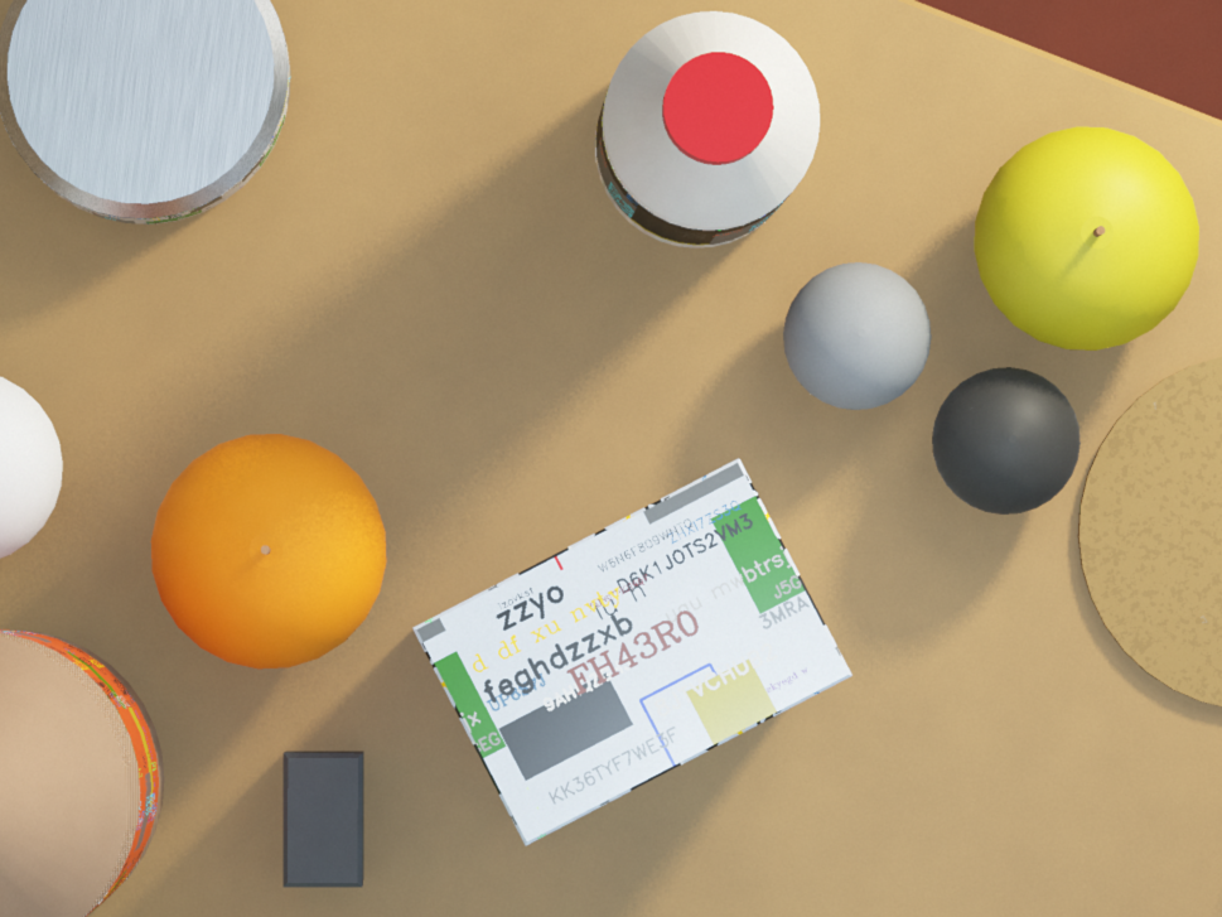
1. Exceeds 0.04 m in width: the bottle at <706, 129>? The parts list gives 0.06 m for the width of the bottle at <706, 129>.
yep
